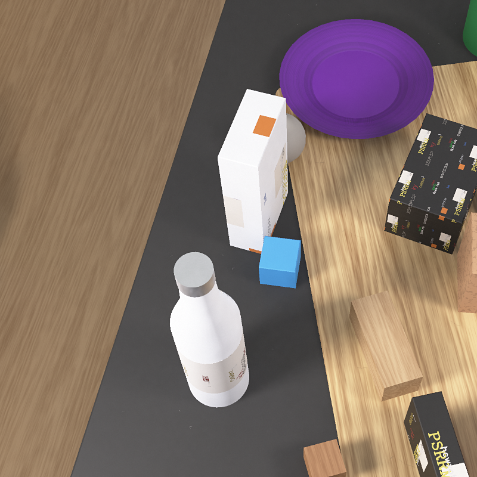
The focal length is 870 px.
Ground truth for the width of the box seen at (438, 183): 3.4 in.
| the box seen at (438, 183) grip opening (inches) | 3.4 |
